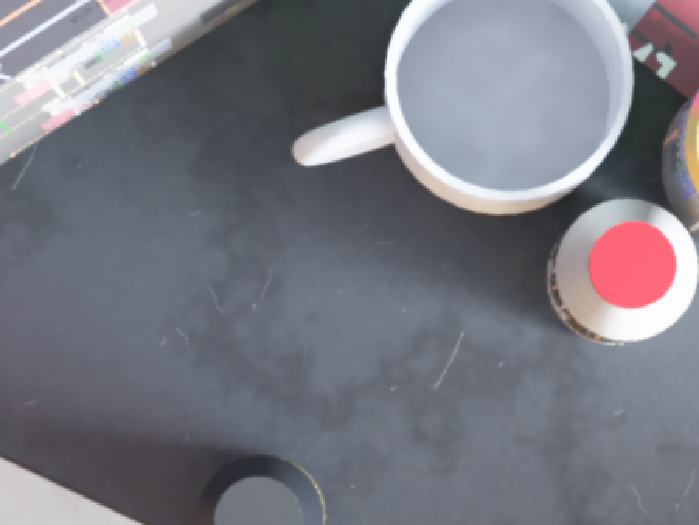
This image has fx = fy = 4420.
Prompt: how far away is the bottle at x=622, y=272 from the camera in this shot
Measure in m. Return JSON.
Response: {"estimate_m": 1.51}

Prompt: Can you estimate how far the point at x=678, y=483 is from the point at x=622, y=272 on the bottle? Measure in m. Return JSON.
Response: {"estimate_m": 0.14}

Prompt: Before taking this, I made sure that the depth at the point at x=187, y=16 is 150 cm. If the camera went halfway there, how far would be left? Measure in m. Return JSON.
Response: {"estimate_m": 0.75}

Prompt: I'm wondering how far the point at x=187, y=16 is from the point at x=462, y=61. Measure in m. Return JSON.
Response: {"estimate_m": 0.13}

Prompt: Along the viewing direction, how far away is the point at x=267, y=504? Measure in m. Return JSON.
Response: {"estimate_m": 1.48}

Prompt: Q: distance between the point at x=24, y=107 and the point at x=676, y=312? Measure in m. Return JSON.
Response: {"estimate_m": 0.23}

